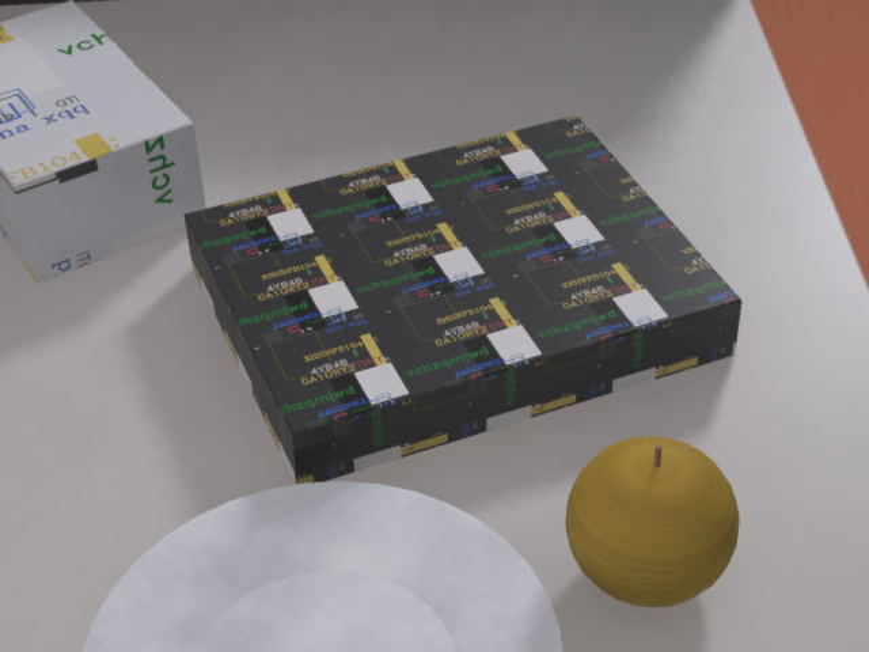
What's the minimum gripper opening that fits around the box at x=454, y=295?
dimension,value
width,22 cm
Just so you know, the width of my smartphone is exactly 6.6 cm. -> 22 cm
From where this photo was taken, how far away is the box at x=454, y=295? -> 72.9 cm
